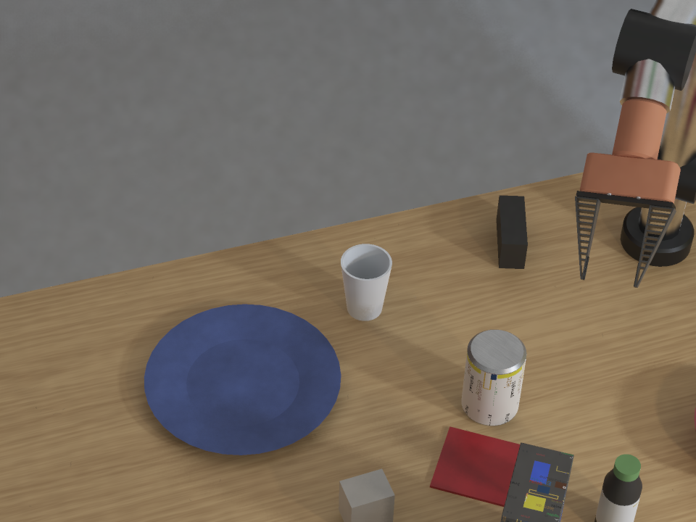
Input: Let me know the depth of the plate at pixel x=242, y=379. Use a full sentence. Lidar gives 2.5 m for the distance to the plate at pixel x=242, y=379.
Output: The distance between the lens and the plate at pixel x=242, y=379 is 2.5 m.
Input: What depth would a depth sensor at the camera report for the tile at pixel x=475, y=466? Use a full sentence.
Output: The camera is separated from the tile at pixel x=475, y=466 by 2.39 m.
